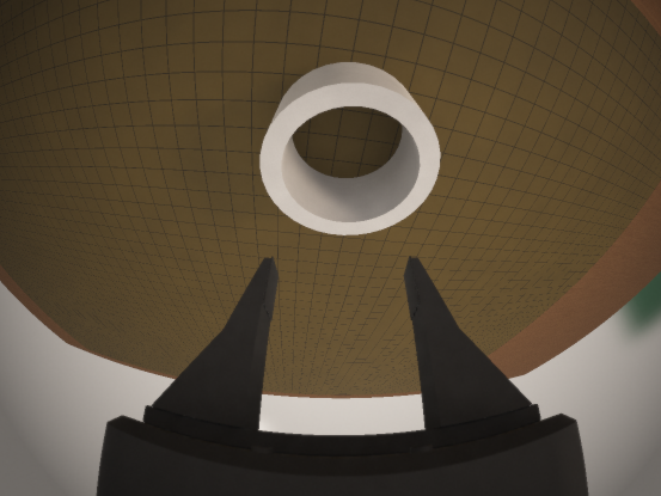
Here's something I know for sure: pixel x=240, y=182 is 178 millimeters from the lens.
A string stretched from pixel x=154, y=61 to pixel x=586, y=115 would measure 282 millimeters.
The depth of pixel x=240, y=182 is 178 millimeters.
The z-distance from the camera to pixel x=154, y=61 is 111 millimeters.
